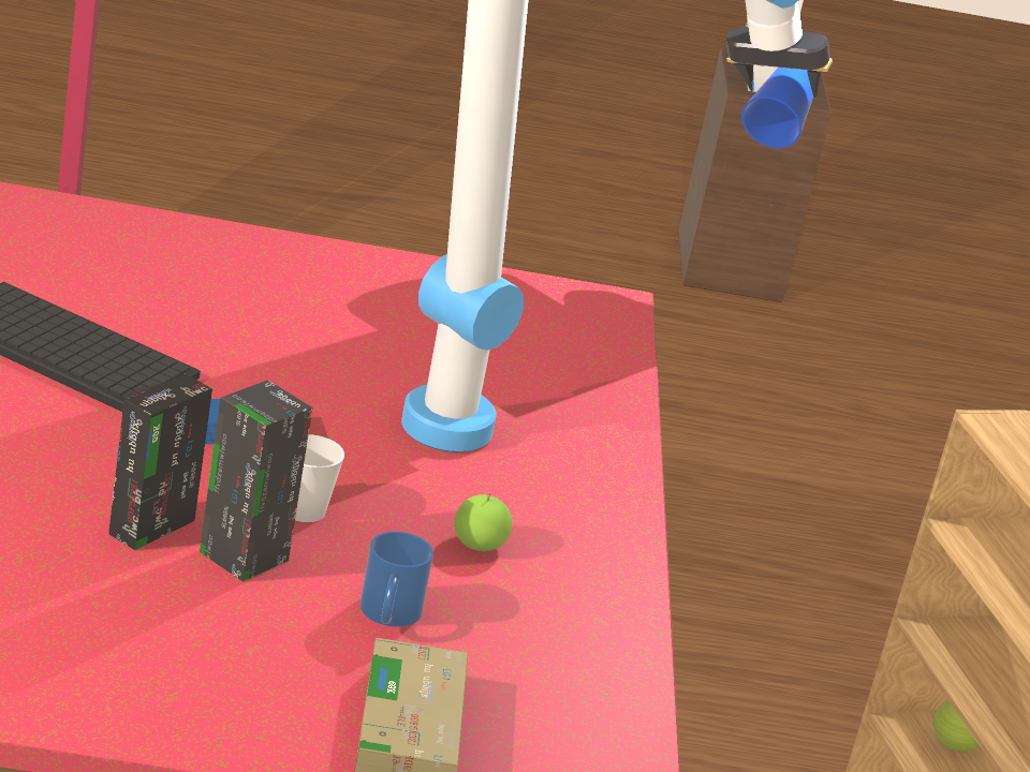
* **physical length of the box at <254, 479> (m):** 0.21
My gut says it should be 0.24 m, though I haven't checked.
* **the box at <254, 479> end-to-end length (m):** 0.21
